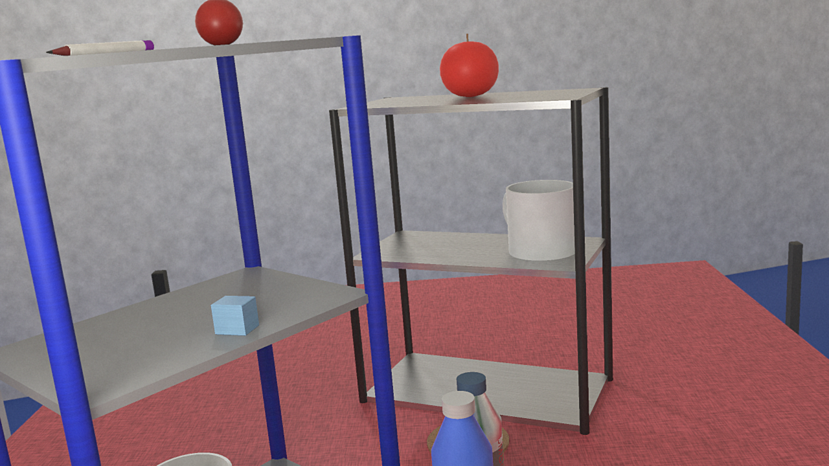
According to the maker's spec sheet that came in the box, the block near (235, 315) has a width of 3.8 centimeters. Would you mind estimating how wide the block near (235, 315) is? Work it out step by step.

Real size ≈ 3.8 cm (from the question)
Answer: 3.8 cm
